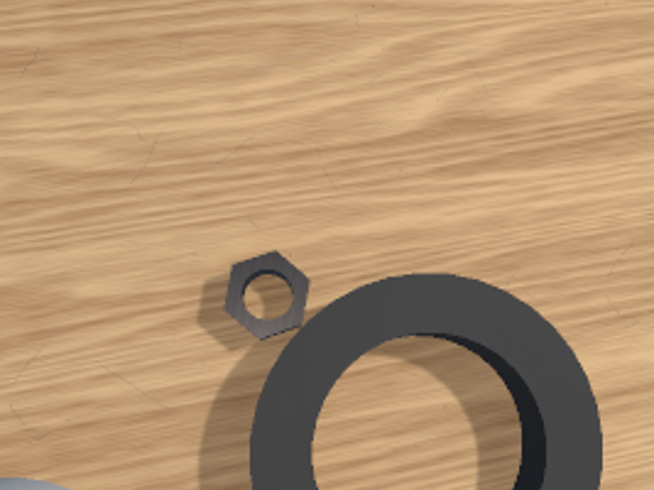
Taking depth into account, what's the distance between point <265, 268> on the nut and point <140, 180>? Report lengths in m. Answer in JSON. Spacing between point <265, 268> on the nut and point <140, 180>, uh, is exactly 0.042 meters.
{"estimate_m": 0.042}

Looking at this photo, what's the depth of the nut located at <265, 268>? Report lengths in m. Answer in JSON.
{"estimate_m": 0.18}

